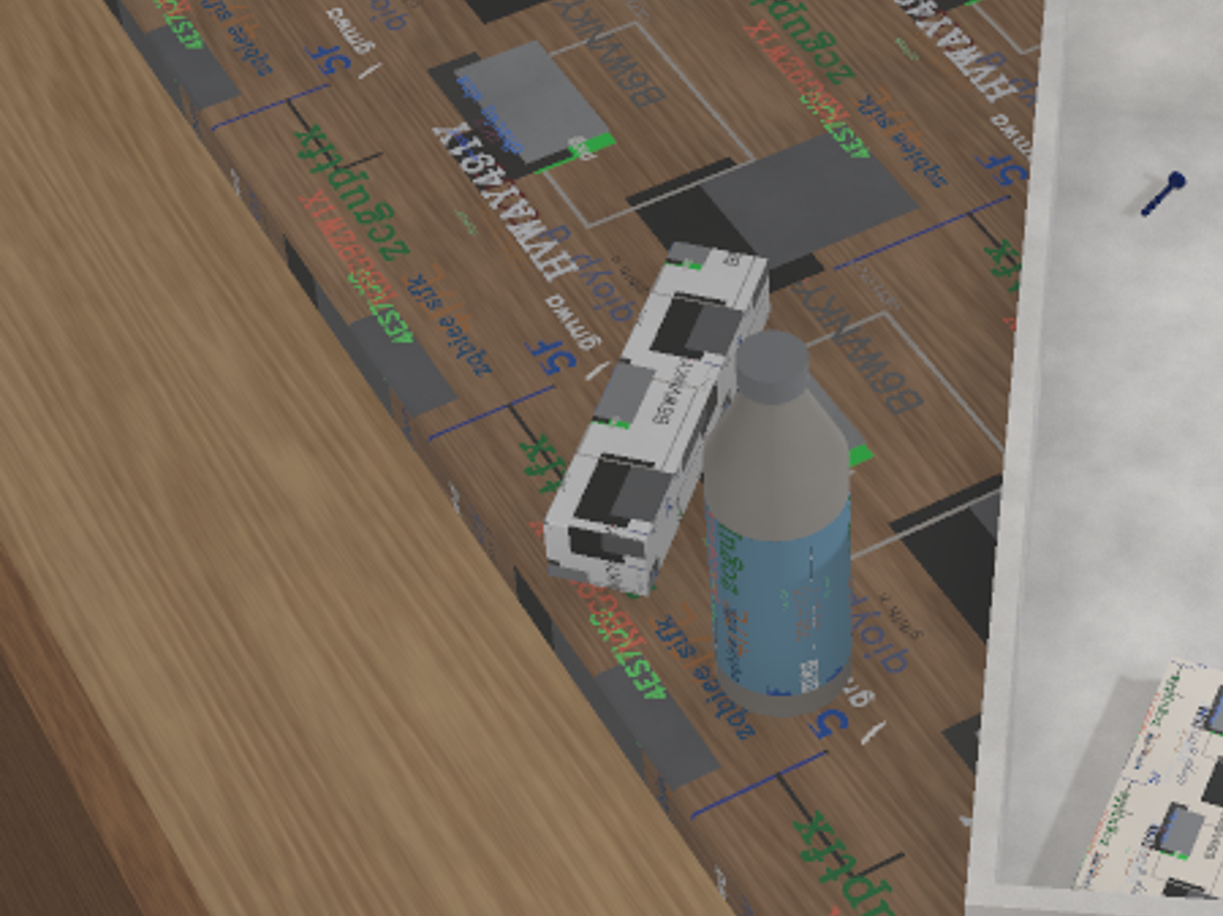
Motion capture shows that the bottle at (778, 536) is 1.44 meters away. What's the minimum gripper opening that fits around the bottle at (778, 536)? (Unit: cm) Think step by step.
Depth = 144.0 cm (from the question)
Endpoints: (709, 528), (850, 520)
Apparent span = √((850 − 709)² + (528 − 520)²) = 141 px
Focal length ≈ 3430 px
Actual span = depth × apparent span / focal length = 144.0 × 141 / 3430 = 5.9 cm
